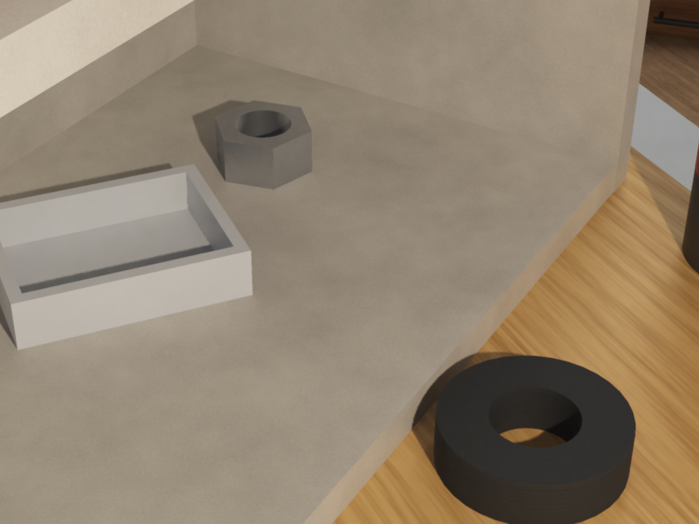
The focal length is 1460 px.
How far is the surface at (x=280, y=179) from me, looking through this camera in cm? 63 centimetres.
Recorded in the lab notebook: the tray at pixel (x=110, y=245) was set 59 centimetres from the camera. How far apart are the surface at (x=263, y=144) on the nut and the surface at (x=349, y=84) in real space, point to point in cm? 10.1 centimetres.
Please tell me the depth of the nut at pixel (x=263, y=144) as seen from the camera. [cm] 62.3 centimetres.
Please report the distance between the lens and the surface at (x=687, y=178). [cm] 67.8 centimetres.
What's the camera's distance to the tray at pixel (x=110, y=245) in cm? 59 centimetres.
